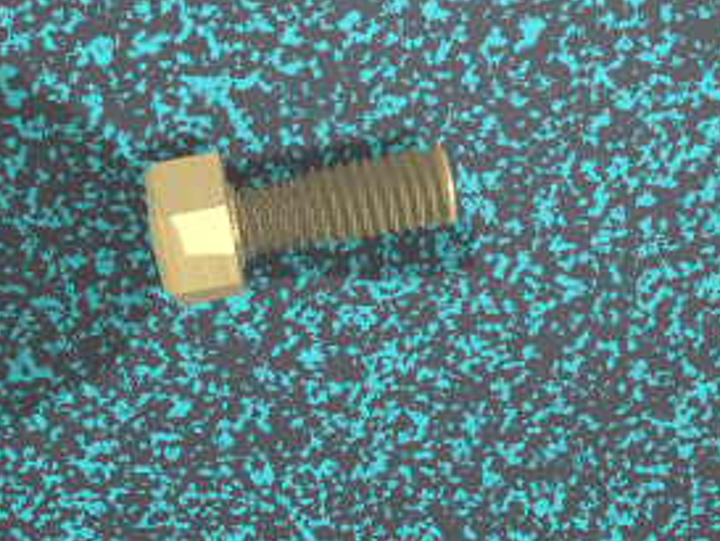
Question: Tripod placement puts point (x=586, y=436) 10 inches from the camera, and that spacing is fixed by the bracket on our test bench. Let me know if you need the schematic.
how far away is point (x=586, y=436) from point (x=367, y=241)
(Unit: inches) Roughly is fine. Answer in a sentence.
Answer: Measured point to point, point (x=367, y=241) and point (x=586, y=436) are 3 inches apart.

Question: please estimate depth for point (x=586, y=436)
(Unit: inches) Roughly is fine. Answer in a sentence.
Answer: The distance from the camera to point (x=586, y=436) is 10 inches.

